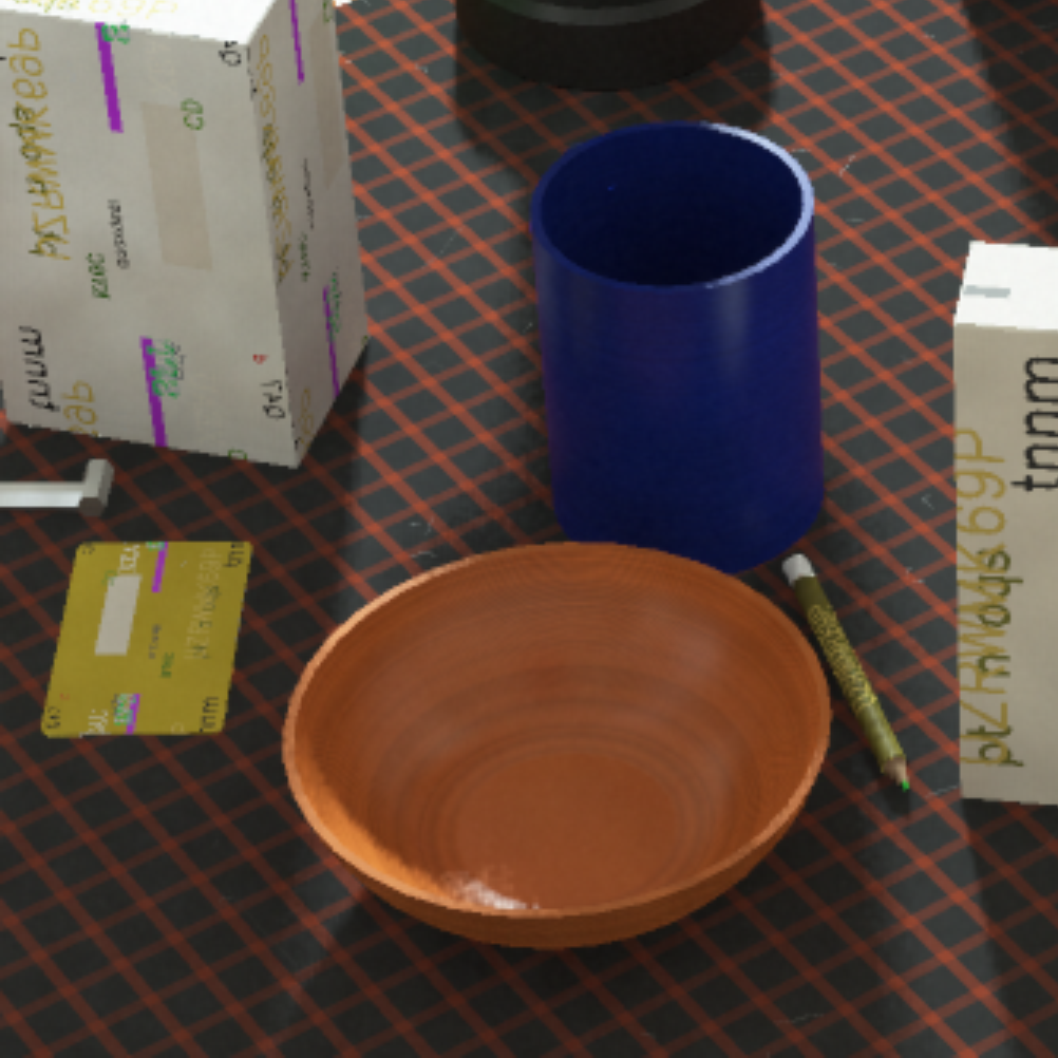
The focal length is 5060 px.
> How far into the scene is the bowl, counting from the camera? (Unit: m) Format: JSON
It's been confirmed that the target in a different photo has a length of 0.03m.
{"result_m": 1.49}
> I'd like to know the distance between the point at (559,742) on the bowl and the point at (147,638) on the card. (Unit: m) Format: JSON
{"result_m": 0.14}
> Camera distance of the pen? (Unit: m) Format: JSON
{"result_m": 1.51}
